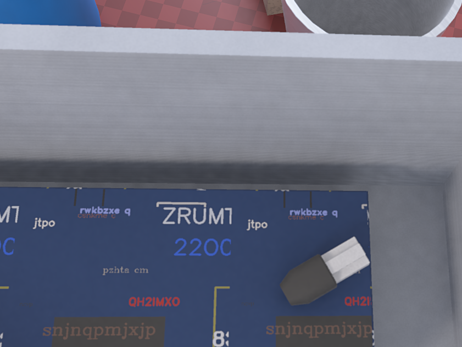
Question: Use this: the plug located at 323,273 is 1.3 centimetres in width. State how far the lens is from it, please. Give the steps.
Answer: True span = 1.3 cm (from the question)
Opposite edges: (314, 256), (333, 288)
Span in the image = √((333 − 314)² + (288 − 256)²) = 37 px
Focal length ≈ 730 px
Distance from the camera = focal length × true span / span in the image = 730 × 1.3 / 37 = 25.6 cm
